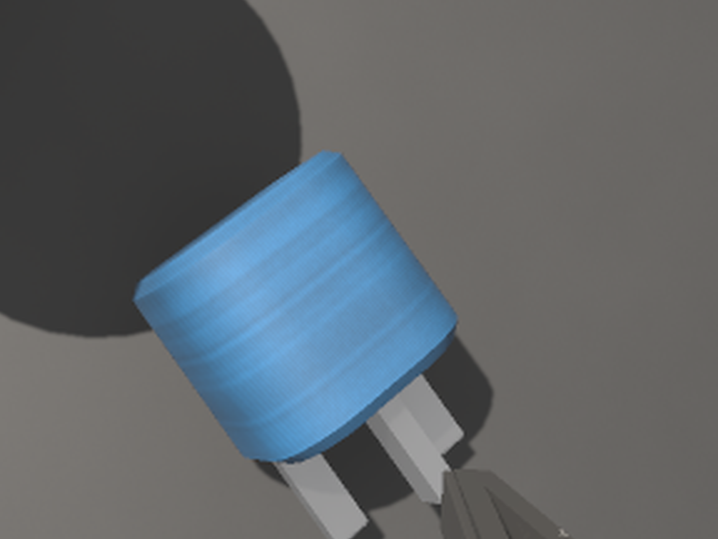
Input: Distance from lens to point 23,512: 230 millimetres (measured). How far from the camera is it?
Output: 230 millimetres
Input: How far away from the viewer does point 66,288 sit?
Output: 238 millimetres
